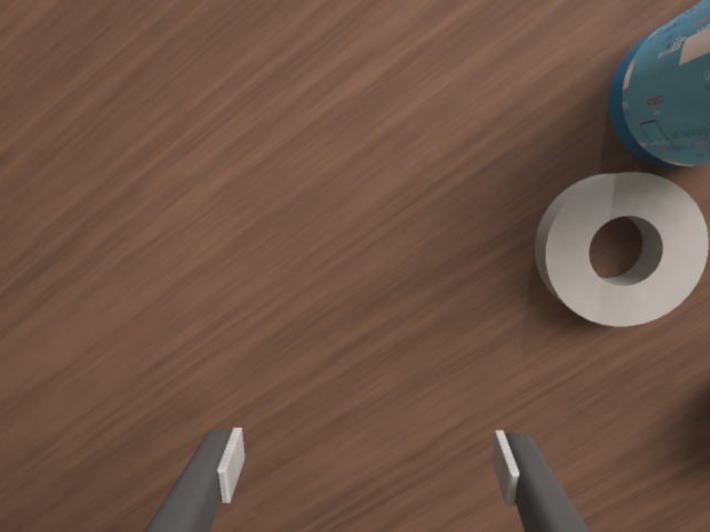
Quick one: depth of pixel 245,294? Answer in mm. 259 millimetres
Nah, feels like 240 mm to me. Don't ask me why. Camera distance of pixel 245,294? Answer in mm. 259 millimetres
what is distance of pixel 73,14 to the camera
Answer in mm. 244 millimetres
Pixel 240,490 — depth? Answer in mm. 279 millimetres
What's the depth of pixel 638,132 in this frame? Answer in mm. 207 millimetres
